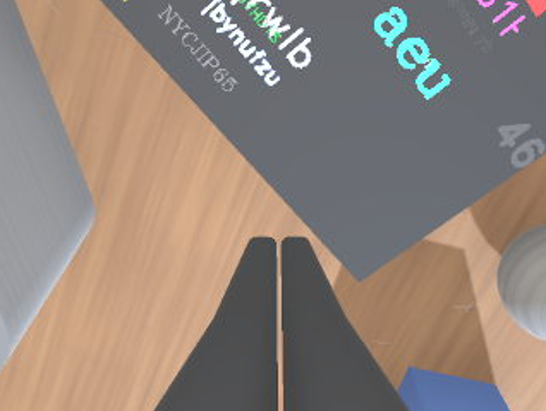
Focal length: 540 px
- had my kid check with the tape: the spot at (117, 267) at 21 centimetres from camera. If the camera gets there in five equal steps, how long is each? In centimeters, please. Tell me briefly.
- It works out to 4.2 centimetres.
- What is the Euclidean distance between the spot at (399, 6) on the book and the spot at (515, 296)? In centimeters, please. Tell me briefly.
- I get 10.5 centimetres.
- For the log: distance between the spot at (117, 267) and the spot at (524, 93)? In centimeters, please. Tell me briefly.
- It comes to 15.6 centimetres.
